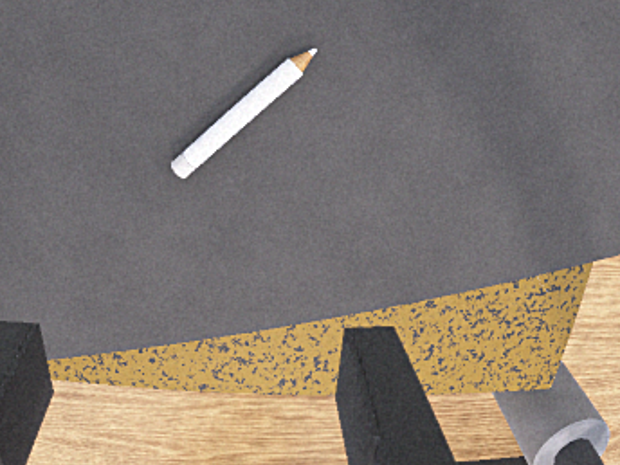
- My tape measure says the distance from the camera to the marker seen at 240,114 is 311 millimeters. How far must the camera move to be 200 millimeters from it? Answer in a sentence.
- It works out to 111 millimeters.
